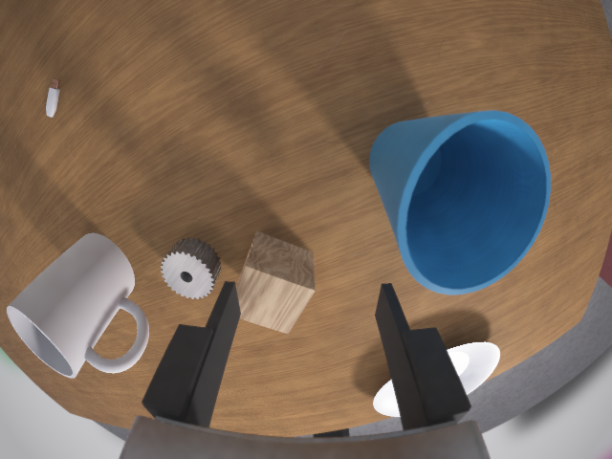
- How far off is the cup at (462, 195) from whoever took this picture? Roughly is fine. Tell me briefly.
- I'd estimate 5 in.
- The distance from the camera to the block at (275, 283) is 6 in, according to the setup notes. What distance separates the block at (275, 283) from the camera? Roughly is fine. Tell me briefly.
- I'll go with the given 6 in.
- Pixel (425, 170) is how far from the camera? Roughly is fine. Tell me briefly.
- That's 6 in.
